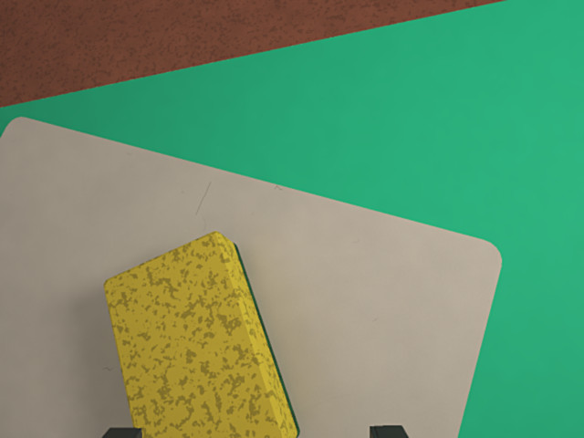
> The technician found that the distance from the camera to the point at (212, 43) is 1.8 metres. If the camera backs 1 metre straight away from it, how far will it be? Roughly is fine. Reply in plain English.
Going by the figure you gave, it's 2.8 metres.
